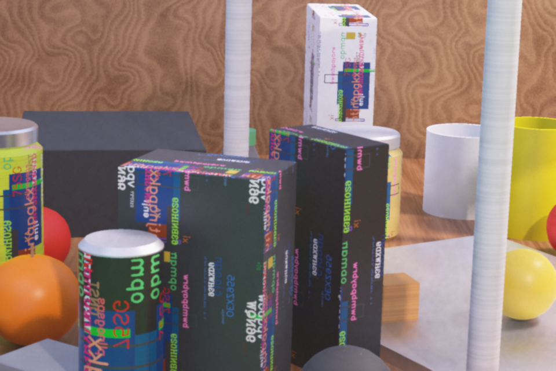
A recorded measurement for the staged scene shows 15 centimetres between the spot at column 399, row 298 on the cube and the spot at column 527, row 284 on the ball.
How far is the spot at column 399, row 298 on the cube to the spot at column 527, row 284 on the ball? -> 15 centimetres.
